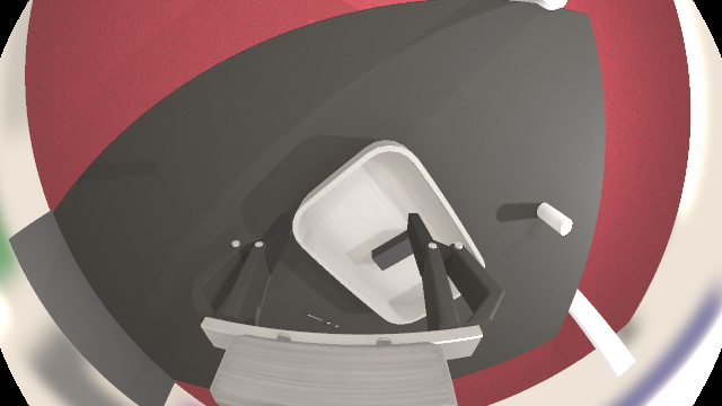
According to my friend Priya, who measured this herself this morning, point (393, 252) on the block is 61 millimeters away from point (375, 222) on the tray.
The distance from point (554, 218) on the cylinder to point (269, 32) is 1632 millimeters.
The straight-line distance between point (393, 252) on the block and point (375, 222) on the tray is 61 millimeters.
